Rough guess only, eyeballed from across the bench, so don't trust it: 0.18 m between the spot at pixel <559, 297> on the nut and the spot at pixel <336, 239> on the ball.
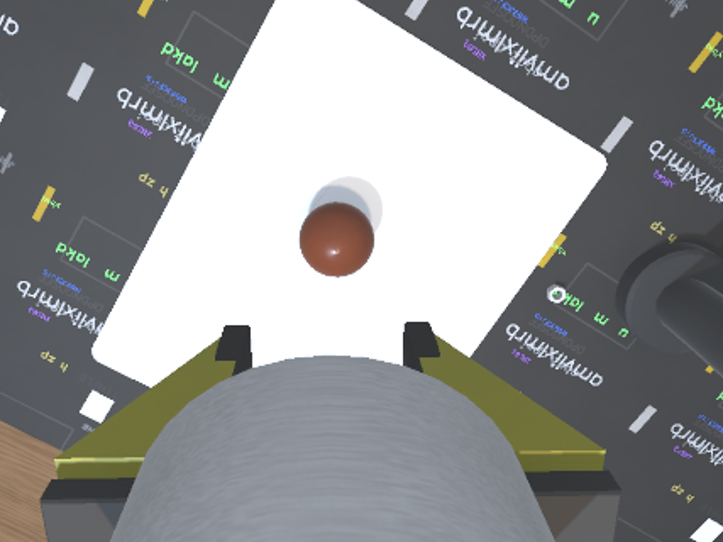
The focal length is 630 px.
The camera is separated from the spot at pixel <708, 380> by 0.574 m.
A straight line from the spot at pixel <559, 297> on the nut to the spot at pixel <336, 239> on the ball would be 0.203 m long.
